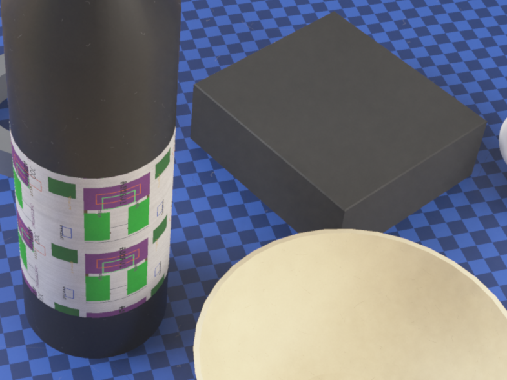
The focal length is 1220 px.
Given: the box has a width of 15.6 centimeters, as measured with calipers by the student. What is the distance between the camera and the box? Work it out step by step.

Actual size = 15.6 cm (given)
Edges: (252, 53), (424, 205)
Size in pixels = √((424 - 252)² + (205 - 53)²) = 230 px
Distance = focal length · actual size / size in pixels = 1220 · 15.6 / 230 = 82.7 cm
